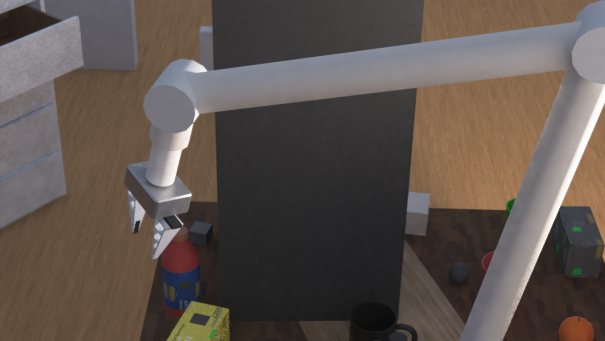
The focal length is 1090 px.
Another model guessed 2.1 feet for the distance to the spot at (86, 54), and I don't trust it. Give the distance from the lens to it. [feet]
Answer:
13.4 feet
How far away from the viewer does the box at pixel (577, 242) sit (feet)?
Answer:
6.7 feet
